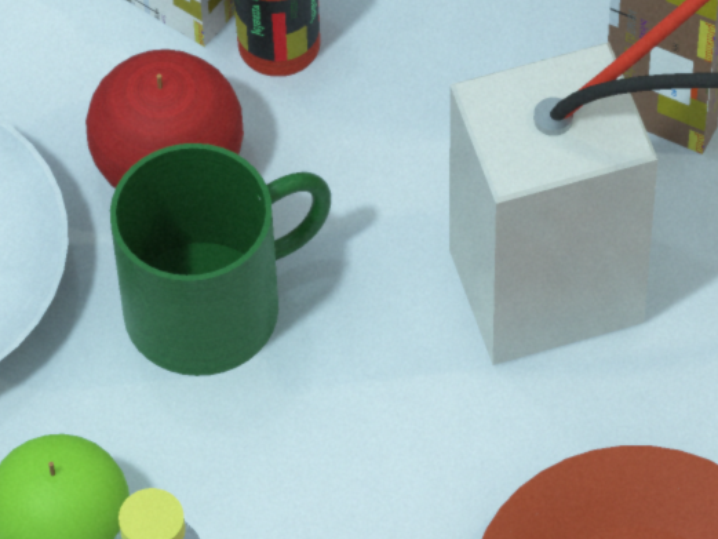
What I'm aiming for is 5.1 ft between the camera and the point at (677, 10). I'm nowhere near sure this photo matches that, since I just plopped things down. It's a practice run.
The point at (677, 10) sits 6 ft from the camera.
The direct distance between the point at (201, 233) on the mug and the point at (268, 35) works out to 0.4 ft.
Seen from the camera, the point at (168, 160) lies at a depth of 6.5 ft.
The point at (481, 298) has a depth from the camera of 6.5 ft.
